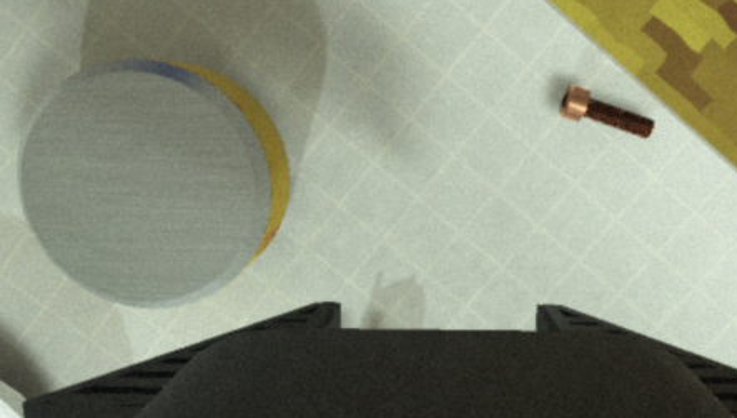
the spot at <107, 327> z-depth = 25.9 cm.
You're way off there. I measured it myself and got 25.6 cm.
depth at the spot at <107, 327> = 25.6 cm.
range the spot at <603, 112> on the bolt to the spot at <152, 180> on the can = 15.6 cm.
